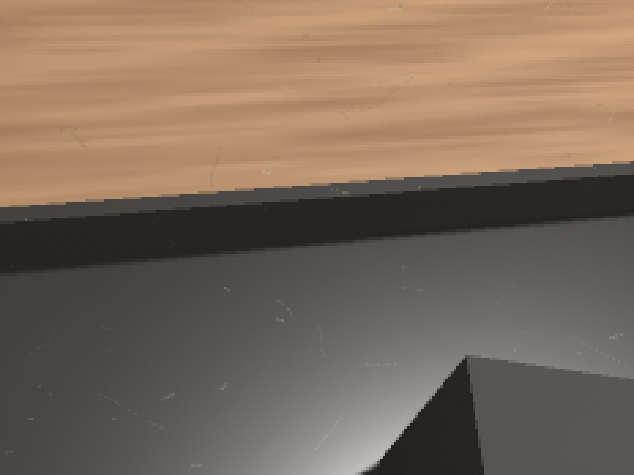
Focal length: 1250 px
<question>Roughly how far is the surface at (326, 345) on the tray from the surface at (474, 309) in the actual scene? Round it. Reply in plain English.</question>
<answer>Straight-line distance, the surface at (326, 345) on the tray to the surface at (474, 309): 4 cm.</answer>
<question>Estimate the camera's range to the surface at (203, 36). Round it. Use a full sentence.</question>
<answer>In camera coordinates, the surface at (203, 36) has a depth of 31 cm.</answer>
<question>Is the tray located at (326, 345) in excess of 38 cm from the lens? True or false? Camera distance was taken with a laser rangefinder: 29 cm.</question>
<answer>False.</answer>
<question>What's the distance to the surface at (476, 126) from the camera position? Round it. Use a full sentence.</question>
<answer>In camera coordinates, the surface at (476, 126) has a depth of 36 cm.</answer>
